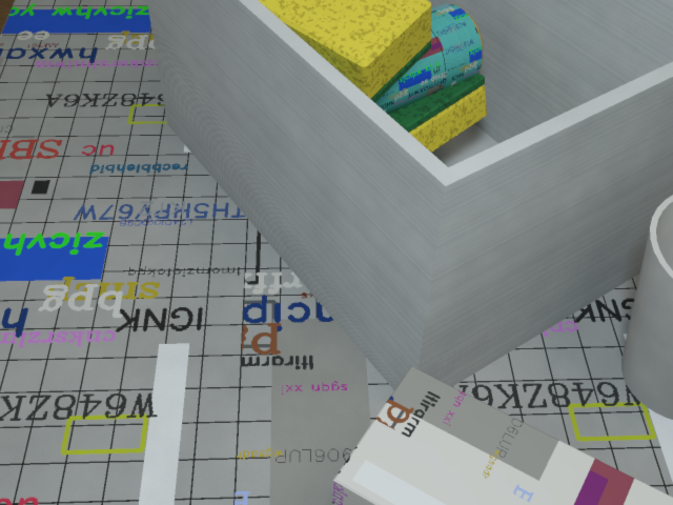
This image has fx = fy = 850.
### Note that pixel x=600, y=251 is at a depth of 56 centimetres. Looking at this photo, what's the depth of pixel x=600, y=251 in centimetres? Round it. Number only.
56

